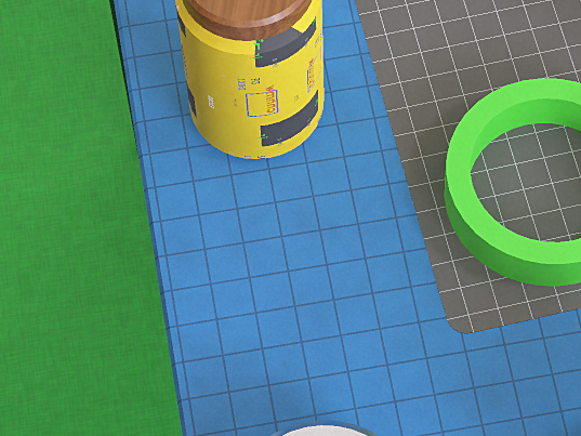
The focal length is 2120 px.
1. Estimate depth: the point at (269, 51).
It's about 92.9 centimeters away.
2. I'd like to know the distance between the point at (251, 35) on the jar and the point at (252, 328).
Straight line: 14.4 centimeters.
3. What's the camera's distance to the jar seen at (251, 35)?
I'd say 91.9 centimeters.
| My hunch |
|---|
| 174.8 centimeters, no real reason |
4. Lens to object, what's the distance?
It's roughly 91.9 centimeters from the lens.
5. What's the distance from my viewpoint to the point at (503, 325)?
Close to 97.9 centimeters.
